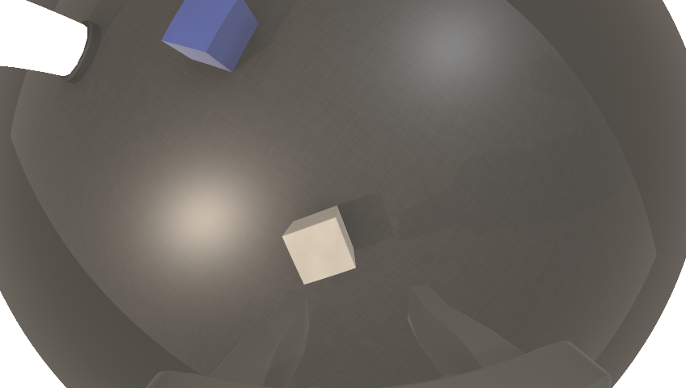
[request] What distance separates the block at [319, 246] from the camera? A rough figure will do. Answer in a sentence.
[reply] The camera is 17 centimeters from the block at [319, 246].
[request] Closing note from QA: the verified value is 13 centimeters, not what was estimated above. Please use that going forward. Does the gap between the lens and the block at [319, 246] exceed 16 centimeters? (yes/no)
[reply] no
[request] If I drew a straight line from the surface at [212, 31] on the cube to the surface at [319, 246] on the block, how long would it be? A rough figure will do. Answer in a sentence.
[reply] I get 13 centimeters.
